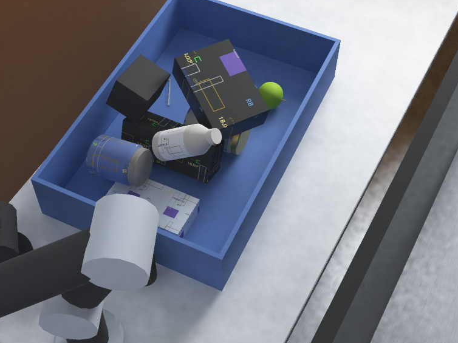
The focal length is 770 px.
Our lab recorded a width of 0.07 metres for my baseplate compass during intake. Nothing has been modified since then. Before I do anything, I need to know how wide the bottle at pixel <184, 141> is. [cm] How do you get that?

Depth ≈ 146.1 cm
Endpoints: (183, 126), (189, 156)
Span in the image = √((189 − 183)² + (156 − 126)²) = 31 px
True span = depth × span in the image / focal length = 146.1 × 31 / 770 = 5.9 cm
